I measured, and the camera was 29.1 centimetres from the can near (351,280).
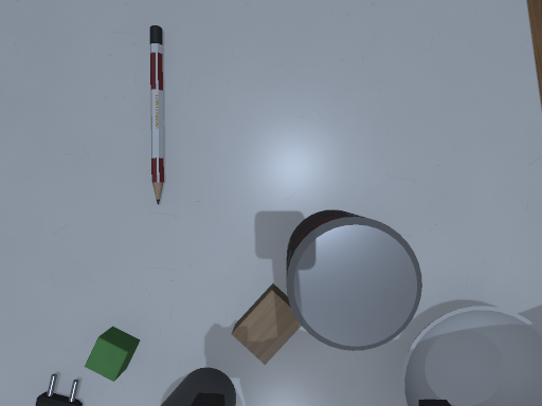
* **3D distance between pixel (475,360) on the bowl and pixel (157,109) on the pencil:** 45 centimetres
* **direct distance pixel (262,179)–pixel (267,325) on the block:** 16 centimetres
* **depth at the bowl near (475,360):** 43.3 centimetres
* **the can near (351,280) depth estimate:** 29.1 centimetres
